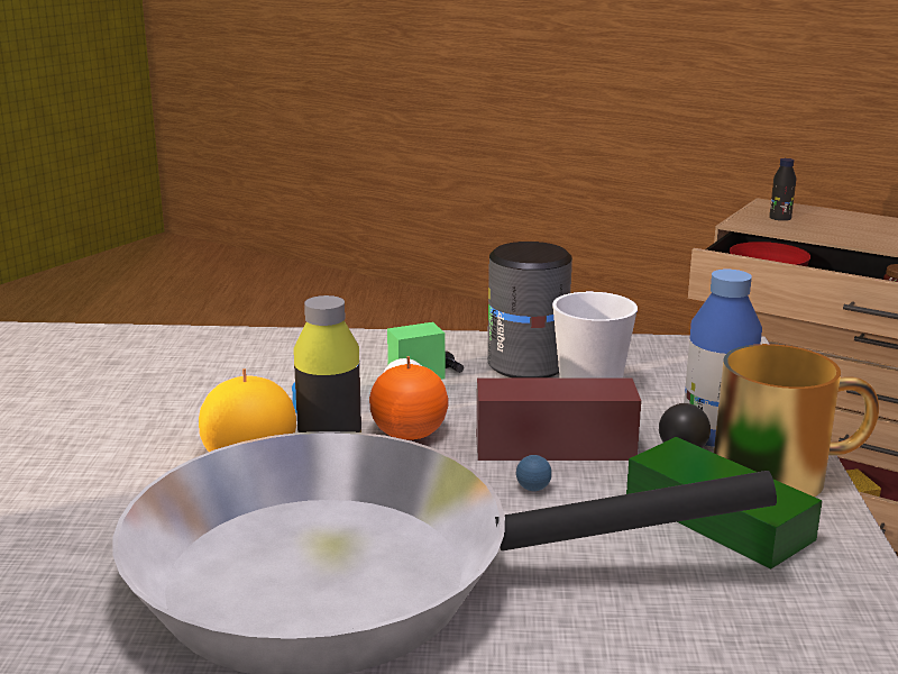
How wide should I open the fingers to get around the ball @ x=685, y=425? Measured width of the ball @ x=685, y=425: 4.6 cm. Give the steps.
True size: about 4.6 cm (from the question)
So the width is 4.6 cm.
